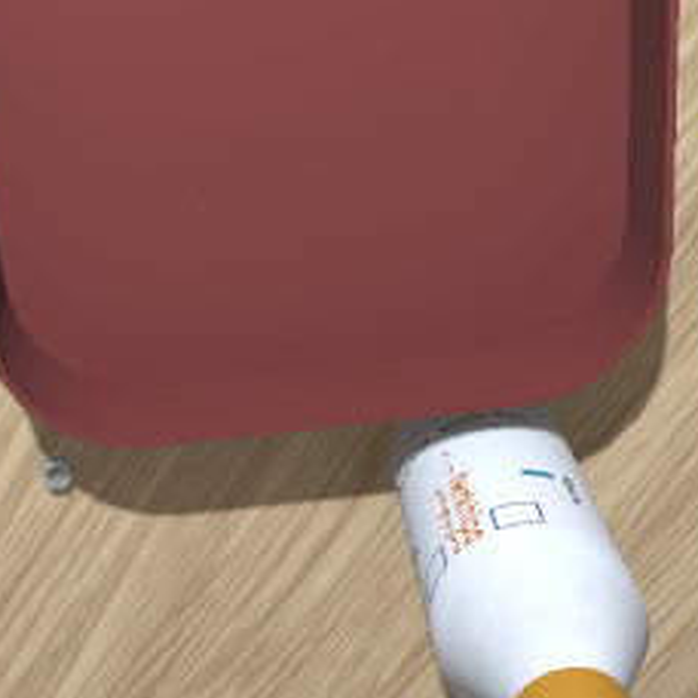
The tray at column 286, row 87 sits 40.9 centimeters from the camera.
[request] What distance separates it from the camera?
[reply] 40.9 centimeters
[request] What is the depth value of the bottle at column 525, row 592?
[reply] 36.2 centimeters
